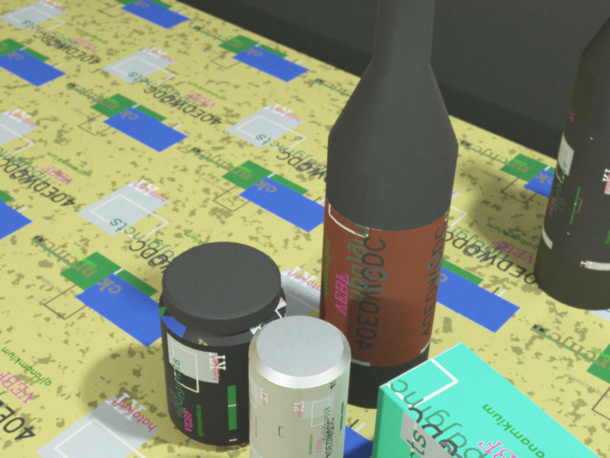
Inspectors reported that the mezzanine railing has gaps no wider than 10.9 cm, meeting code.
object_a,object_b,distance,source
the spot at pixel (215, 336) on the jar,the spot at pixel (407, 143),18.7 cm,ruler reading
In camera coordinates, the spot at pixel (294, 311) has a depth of 86.6 cm.
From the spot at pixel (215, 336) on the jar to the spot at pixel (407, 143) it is 18.7 cm.
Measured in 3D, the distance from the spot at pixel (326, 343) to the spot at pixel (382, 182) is 11.6 cm.
